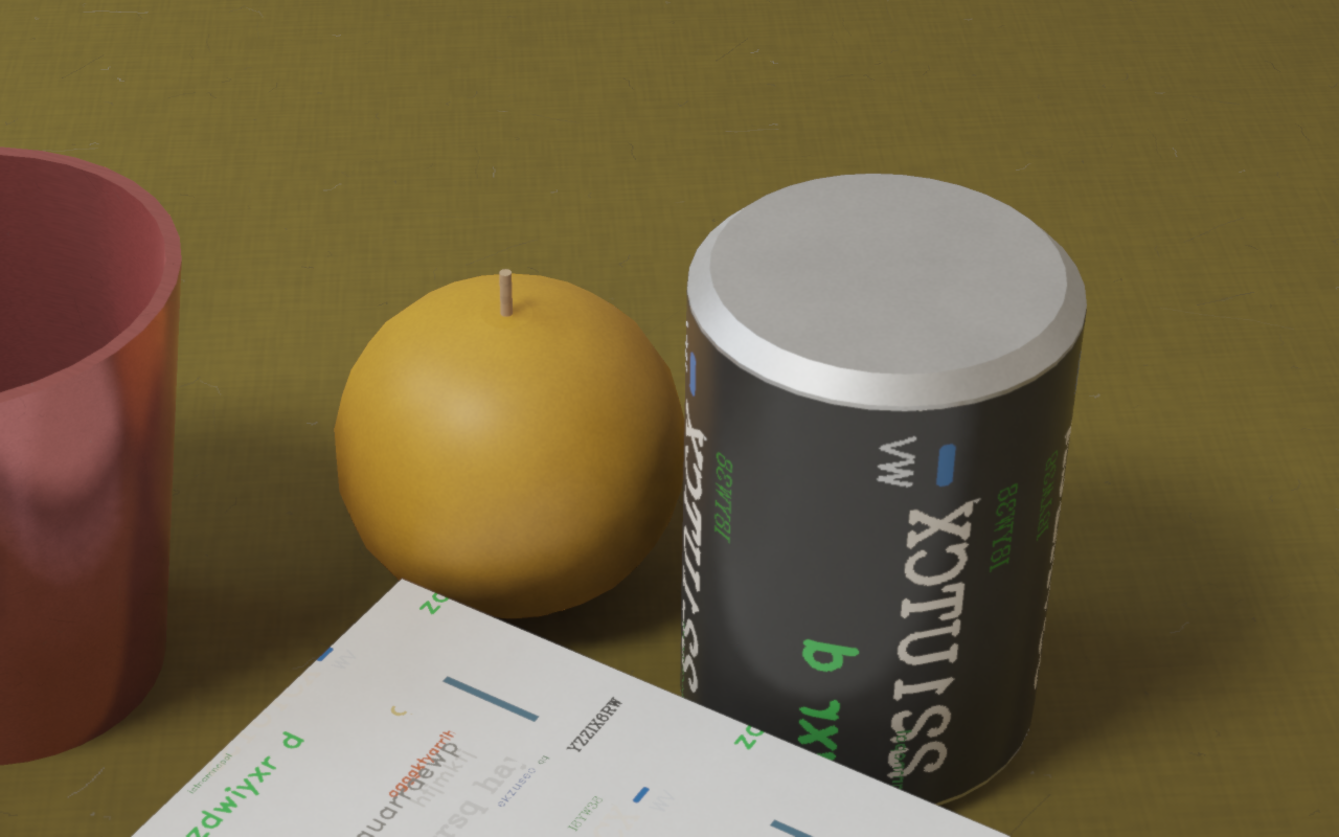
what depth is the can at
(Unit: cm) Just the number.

46

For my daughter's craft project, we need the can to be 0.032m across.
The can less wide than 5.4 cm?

nope

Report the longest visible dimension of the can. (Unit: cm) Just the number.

11.4

